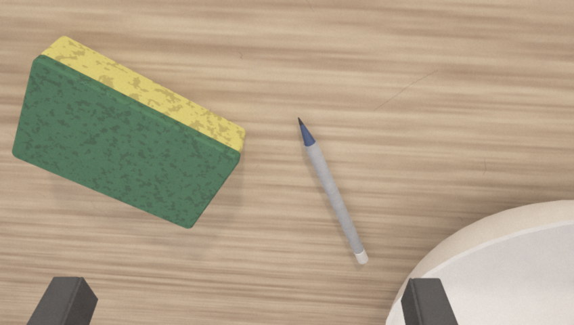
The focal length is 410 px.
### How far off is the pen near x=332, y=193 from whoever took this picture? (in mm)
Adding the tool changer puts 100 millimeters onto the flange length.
229 millimeters.

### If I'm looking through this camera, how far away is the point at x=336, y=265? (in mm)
281 millimeters.

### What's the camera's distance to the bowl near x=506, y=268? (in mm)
268 millimeters.

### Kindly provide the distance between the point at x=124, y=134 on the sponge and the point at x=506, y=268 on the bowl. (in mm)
245 millimeters.

